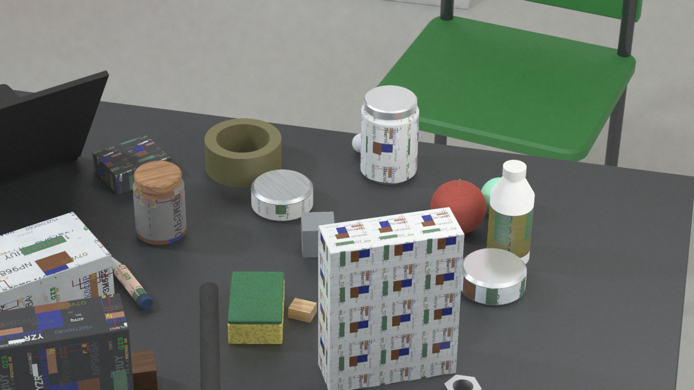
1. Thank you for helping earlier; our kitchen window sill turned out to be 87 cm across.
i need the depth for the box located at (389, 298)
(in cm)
193
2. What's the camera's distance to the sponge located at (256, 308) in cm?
206
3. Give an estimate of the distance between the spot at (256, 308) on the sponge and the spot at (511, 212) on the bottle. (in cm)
35
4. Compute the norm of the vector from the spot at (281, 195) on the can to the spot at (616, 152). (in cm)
138
